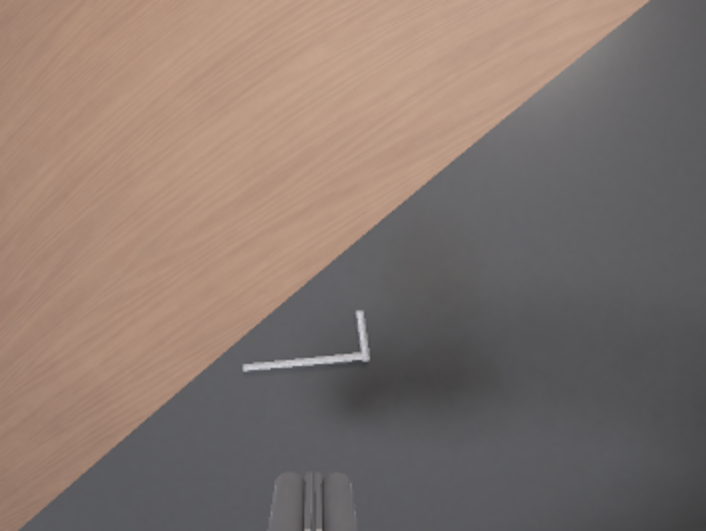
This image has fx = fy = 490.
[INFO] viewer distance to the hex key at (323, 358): 20.5 cm
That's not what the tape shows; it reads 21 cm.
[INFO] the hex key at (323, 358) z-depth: 21 cm
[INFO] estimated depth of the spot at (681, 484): 18.8 cm
